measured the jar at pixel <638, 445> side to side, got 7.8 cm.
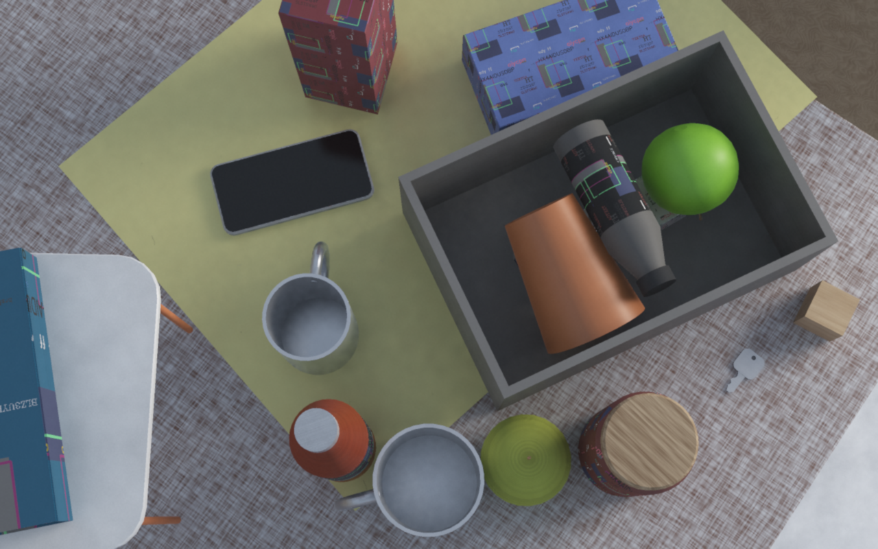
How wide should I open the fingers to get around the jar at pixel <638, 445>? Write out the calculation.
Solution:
Actual span ≈ 7.8 cm, as given
No estimate is needed, so the answer is 7.8 cm.
